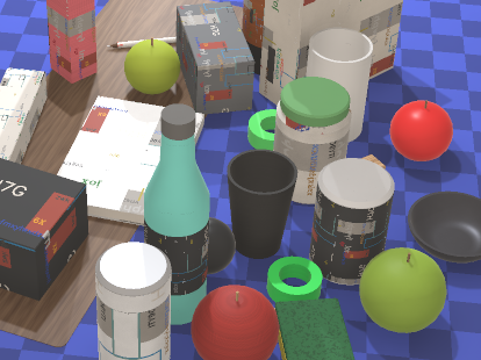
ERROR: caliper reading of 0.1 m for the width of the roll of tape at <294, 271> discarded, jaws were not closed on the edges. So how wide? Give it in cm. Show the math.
Distance from the camera ≈ 118.0 cm
Edges: (267, 279), (321, 279)
Size in pixels = 321 - 267 = 54 px
Focal length ≈ 1200 px
Real size = distance from the camera × size in pixels / focal length = 118.0 × 54 / 1200 = 5.3 cm
